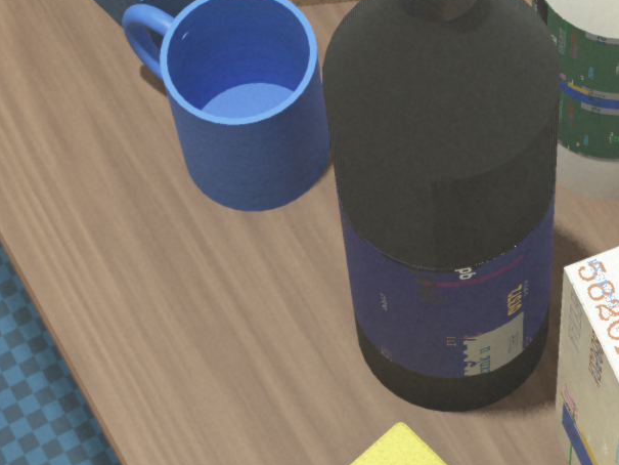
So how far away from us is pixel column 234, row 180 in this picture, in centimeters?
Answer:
107.3 cm
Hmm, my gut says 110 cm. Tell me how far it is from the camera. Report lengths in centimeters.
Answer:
107.3 cm
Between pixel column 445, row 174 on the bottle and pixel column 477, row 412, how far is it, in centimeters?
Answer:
23.5 cm
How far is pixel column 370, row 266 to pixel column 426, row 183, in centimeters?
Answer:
10.1 cm
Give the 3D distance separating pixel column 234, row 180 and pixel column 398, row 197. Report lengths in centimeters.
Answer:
22.3 cm
